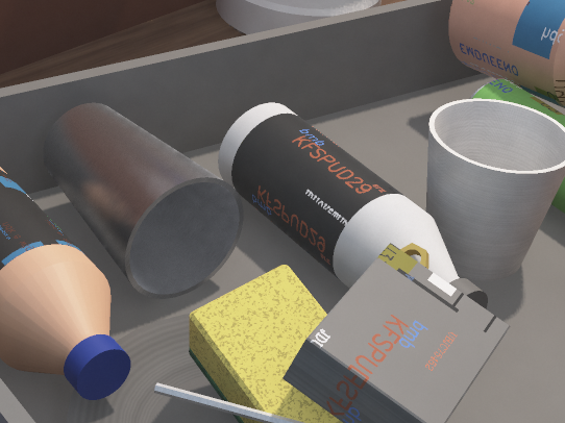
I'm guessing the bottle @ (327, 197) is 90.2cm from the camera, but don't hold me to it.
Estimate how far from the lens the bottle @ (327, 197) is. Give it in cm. About 73.6cm.
